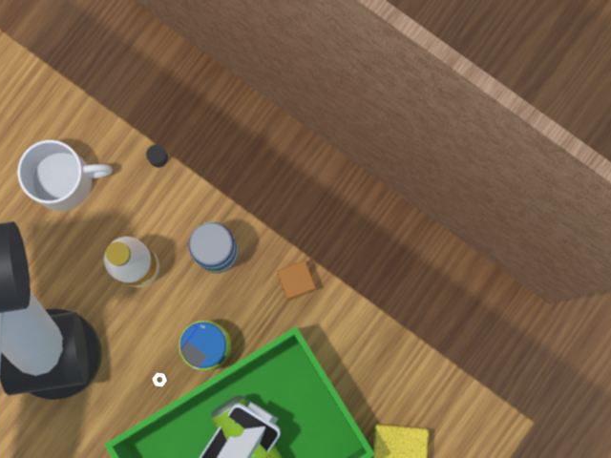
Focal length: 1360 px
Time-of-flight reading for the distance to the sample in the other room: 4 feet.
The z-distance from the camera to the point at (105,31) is 9 feet.
